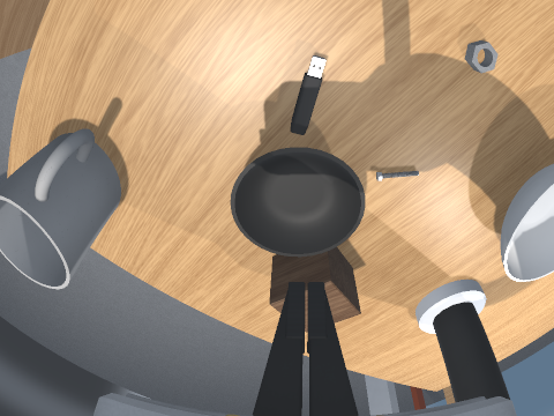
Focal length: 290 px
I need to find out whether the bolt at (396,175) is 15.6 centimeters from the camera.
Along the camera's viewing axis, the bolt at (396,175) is 19.9 centimeters out.
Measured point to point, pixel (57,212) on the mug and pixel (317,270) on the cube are 18.6 centimeters apart.
